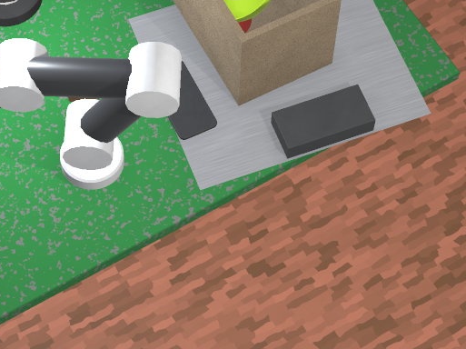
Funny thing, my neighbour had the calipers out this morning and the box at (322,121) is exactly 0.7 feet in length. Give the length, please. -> 0.7 feet
